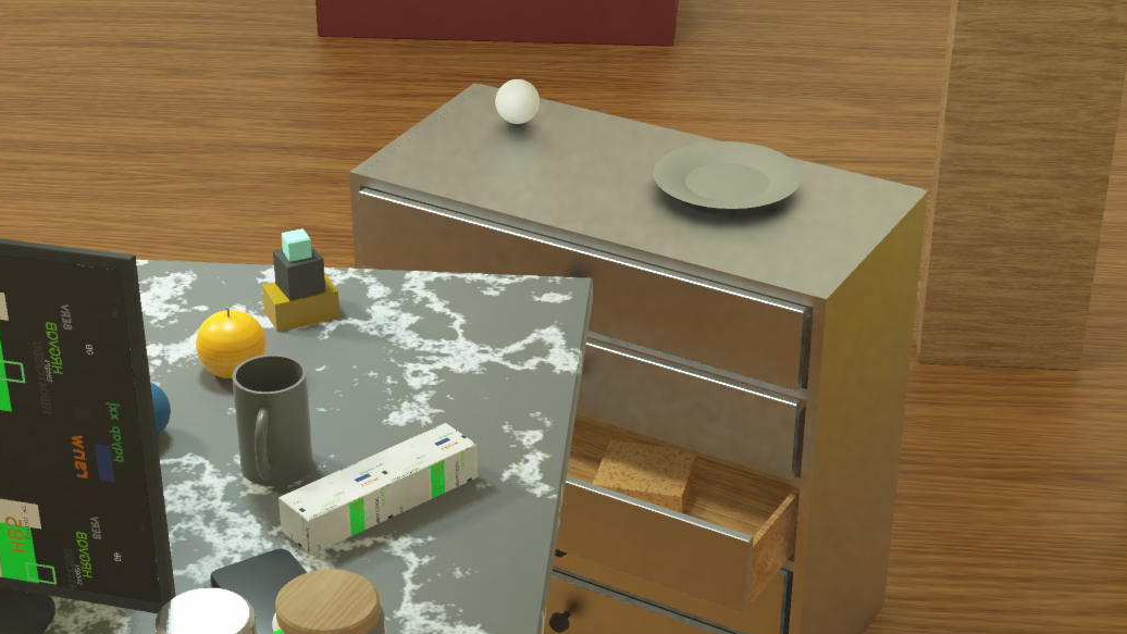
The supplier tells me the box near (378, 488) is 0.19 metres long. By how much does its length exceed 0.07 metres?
0.12 metres
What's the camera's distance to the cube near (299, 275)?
Approximately 2.17 metres
